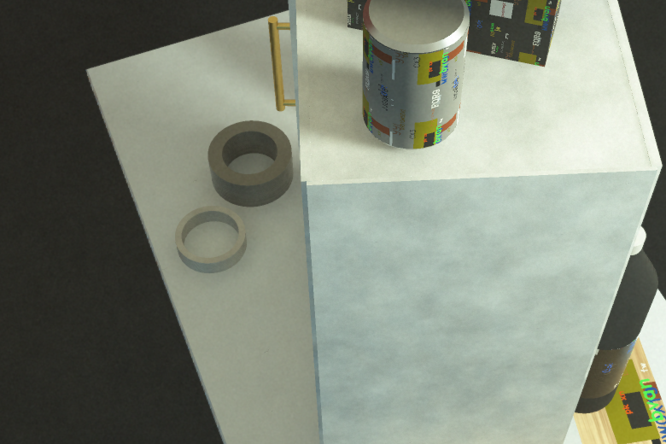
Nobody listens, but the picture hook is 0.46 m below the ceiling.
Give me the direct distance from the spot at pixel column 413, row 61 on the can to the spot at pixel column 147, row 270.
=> 1.572 m.
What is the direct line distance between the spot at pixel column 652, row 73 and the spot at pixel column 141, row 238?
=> 1.221 m.
